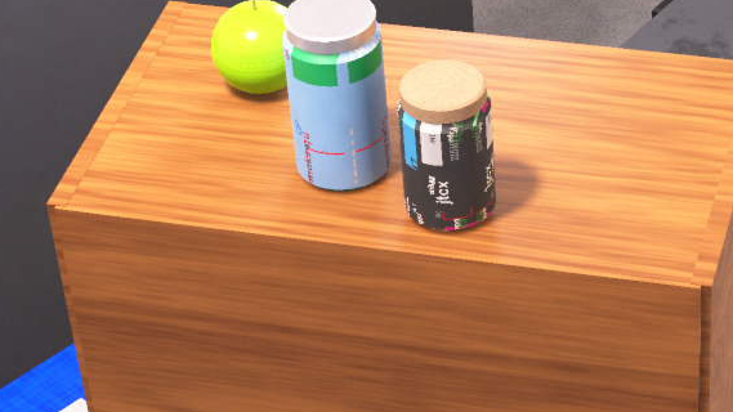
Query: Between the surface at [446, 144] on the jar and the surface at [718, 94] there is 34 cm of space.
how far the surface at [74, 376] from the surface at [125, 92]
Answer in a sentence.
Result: It comes to 69 cm.
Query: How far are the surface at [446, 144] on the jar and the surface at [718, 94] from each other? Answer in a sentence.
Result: It comes to 34 cm.
